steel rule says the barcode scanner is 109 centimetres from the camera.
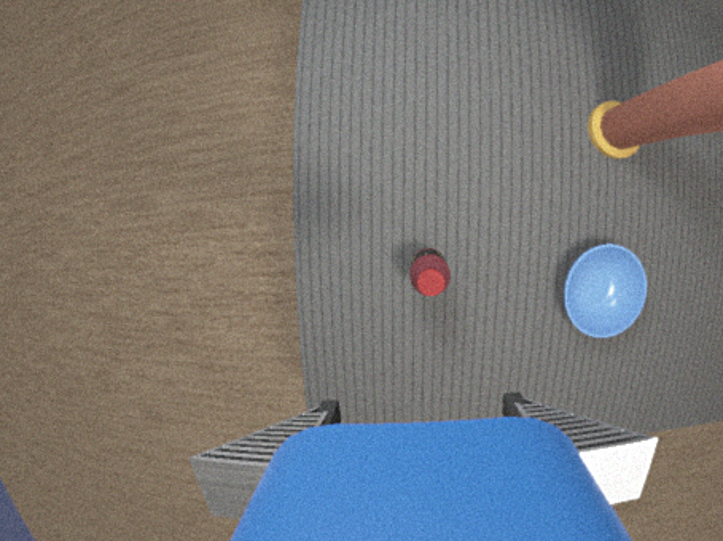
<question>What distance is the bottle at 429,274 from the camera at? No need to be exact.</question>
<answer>The depth of the bottle at 429,274 is 42 centimetres.</answer>
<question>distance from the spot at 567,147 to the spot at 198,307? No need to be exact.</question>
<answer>Measured in 3D, the distance from the spot at 567,147 to the spot at 198,307 is 163 centimetres.</answer>
